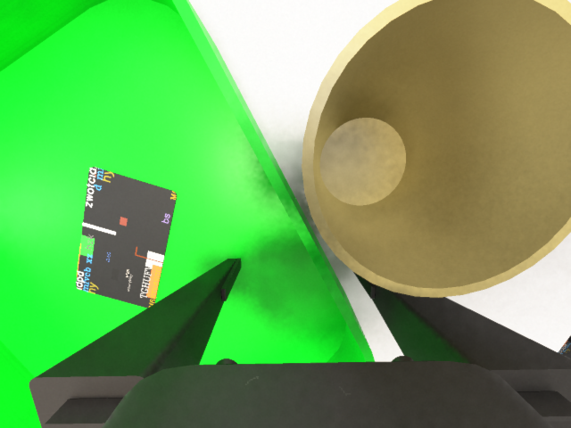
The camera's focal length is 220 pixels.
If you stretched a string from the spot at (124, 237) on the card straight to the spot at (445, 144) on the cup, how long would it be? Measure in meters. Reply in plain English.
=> I get 0.188 meters.
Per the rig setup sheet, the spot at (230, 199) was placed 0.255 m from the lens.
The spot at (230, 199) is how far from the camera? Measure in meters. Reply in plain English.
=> Depth: 0.255 meters.
